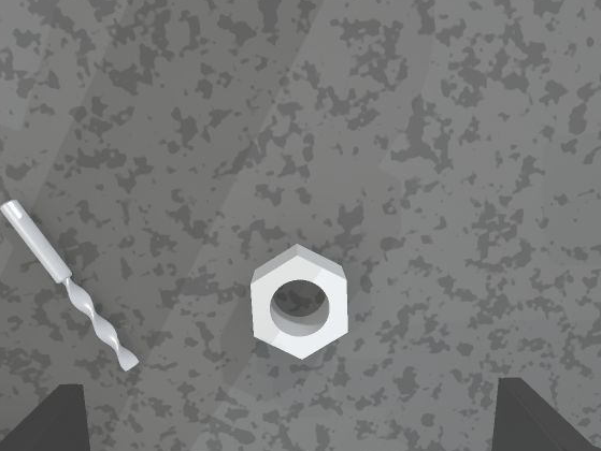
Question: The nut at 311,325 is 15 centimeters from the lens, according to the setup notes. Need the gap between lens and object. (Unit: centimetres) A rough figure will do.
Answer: 15 centimeters

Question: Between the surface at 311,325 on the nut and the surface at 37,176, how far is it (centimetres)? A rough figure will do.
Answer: 11 centimeters

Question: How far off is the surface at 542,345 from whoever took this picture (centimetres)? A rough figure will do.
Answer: 16 centimeters

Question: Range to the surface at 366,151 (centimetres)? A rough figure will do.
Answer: 15 centimeters

